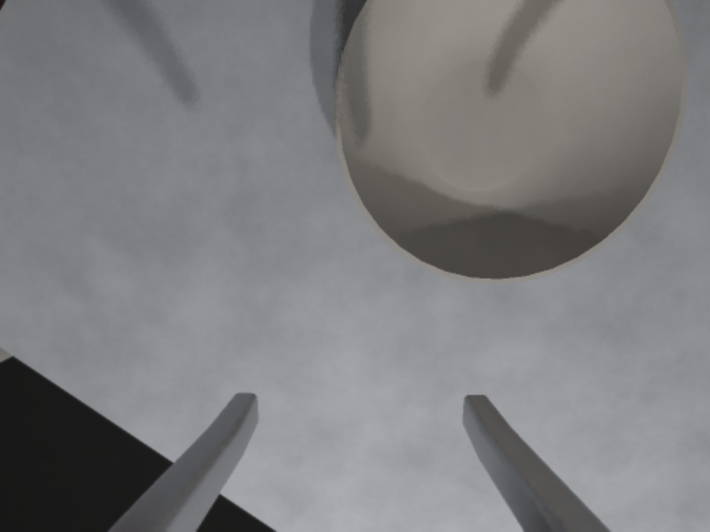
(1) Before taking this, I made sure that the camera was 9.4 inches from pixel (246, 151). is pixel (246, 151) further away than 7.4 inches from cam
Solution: Yep
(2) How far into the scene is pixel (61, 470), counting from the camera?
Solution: About 52.1 inches
